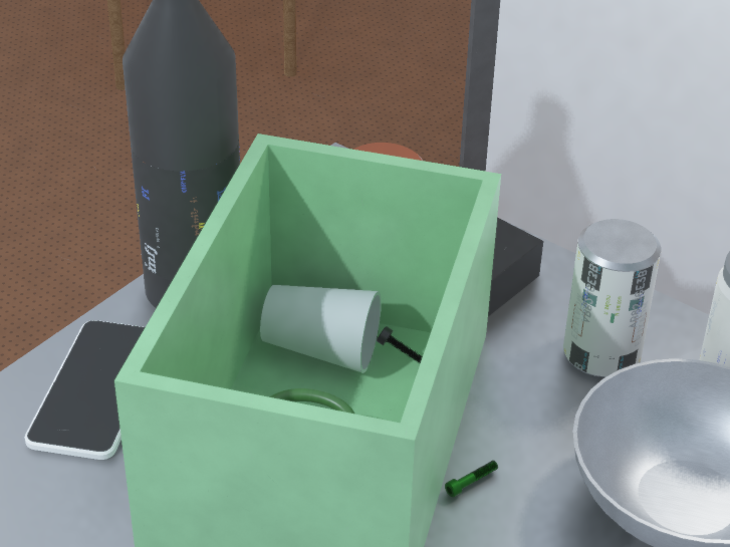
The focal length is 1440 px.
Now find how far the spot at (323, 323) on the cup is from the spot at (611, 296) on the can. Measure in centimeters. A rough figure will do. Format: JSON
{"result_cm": 23}
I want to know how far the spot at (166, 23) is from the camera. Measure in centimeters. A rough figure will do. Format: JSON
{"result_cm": 109}
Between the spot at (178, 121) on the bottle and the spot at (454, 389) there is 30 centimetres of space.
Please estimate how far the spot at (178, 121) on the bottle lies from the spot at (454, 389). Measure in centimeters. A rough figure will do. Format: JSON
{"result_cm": 30}
